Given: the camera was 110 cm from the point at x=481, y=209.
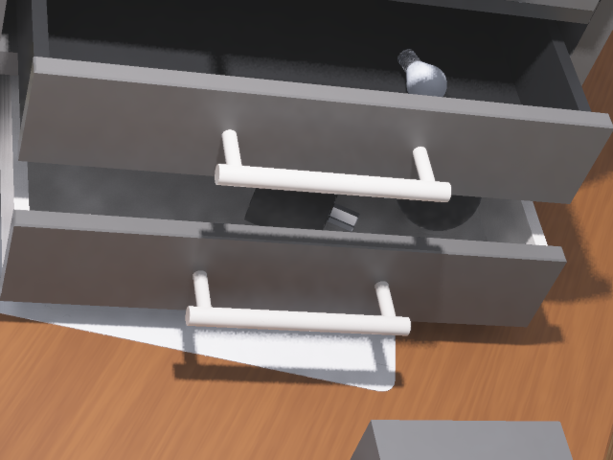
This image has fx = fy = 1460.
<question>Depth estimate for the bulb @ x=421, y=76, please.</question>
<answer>Approximately 99.6 cm.</answer>
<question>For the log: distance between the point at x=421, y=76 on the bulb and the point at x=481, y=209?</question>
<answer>Approximately 14.7 cm.</answer>
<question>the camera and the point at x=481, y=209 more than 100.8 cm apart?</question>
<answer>Yes.</answer>
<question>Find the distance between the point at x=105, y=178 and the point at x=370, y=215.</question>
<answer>Approximately 19.5 cm.</answer>
